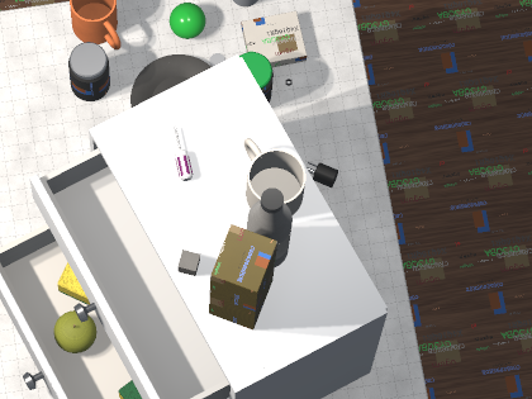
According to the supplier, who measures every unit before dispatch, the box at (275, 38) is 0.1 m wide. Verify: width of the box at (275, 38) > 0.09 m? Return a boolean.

true

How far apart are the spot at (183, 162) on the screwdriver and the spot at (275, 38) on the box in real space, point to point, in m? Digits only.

0.55

